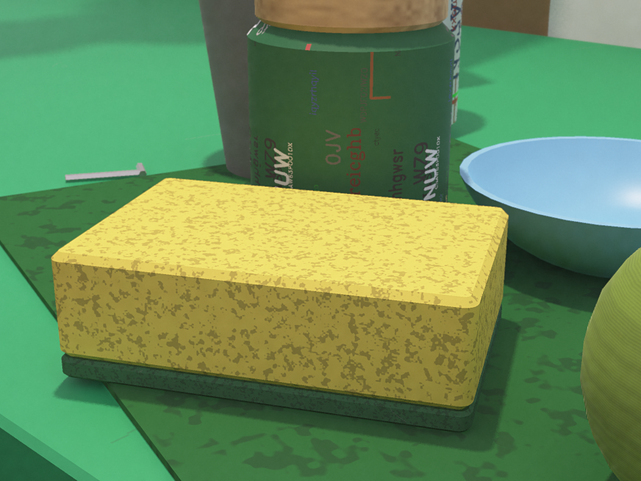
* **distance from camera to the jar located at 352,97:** 311 millimetres
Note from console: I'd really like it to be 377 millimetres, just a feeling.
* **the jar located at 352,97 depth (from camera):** 311 millimetres
